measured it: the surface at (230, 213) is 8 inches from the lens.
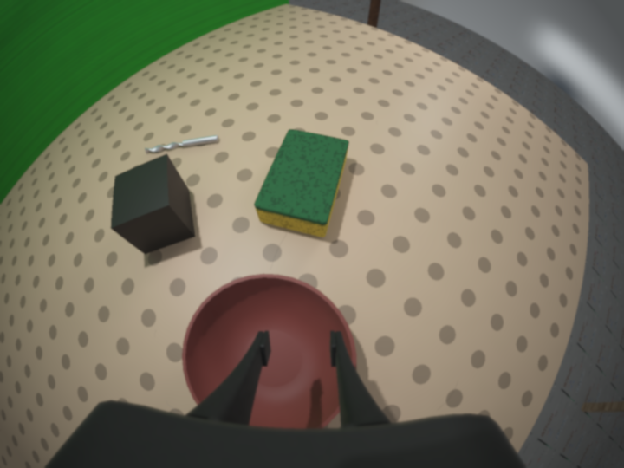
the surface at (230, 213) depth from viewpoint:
8 inches
